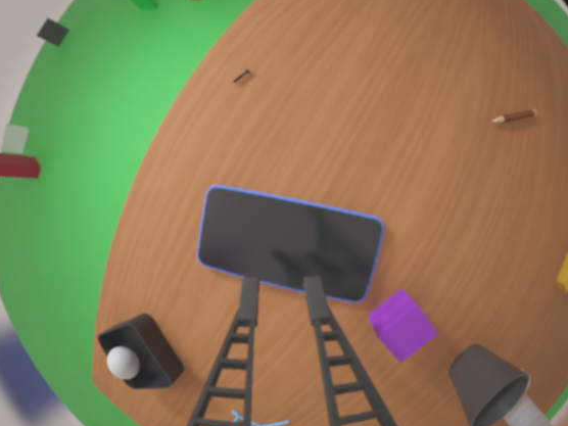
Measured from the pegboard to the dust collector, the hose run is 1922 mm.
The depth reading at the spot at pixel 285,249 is 170 mm.
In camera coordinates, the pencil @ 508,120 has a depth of 137 mm.
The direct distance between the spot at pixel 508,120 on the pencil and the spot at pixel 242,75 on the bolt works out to 271 mm.
